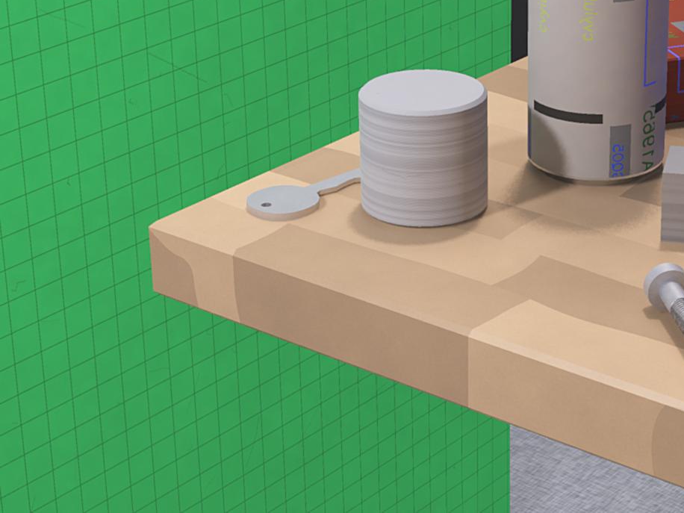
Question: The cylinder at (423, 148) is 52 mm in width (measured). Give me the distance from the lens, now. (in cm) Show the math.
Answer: Actual size ~ 5.2 cm, as given
Endpoints: (360, 149), (487, 148)
Size in pixels = sqrt((487 - 360)**2 + (149 - 148)**2) = 127 px
Focal length ~ 1990 px
Distance = focal length * actual size / size in pixels = 1990 * 5.2 / 127 = 81.5 cm
